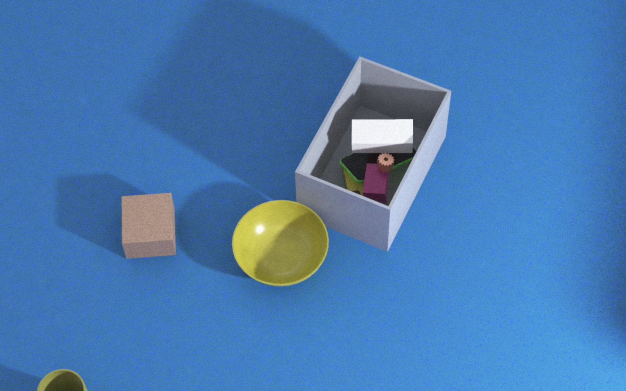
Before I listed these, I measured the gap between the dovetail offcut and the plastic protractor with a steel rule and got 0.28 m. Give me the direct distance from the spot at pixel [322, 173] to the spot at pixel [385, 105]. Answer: 0.2 m.
